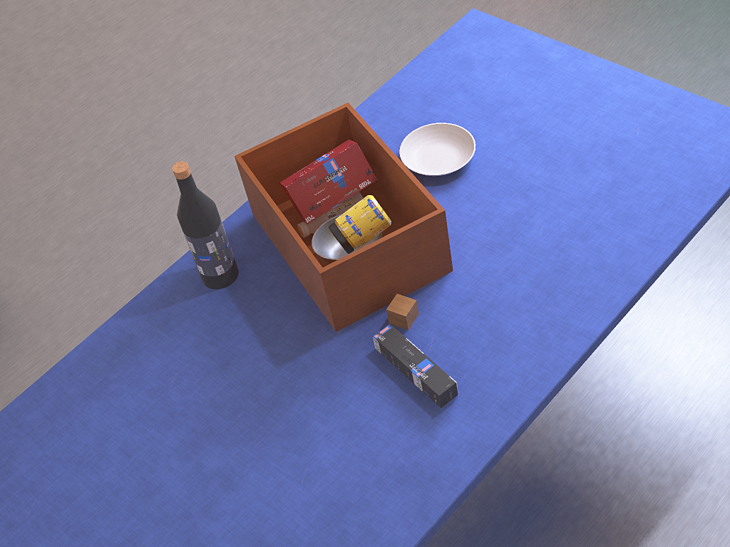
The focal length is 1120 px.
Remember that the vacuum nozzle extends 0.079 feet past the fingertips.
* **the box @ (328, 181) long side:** 0.6 feet.
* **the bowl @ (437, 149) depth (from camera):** 7.8 feet.
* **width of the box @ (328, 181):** 0.3 feet.
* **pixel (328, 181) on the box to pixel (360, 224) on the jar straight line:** 0.5 feet.
